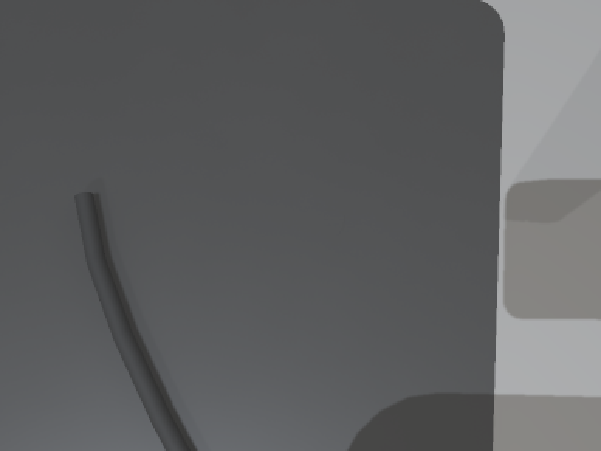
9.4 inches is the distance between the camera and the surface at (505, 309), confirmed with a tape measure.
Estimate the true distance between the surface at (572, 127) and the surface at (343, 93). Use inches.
about 3.1 inches
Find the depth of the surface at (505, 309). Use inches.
9.4 inches
